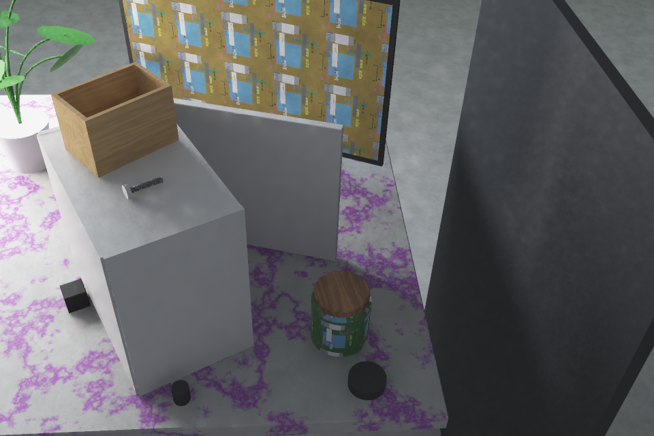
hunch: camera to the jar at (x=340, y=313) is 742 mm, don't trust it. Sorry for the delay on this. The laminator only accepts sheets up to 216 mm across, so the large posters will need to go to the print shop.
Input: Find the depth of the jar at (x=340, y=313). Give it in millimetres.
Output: 955
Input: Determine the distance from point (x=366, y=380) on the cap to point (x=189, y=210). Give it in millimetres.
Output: 349
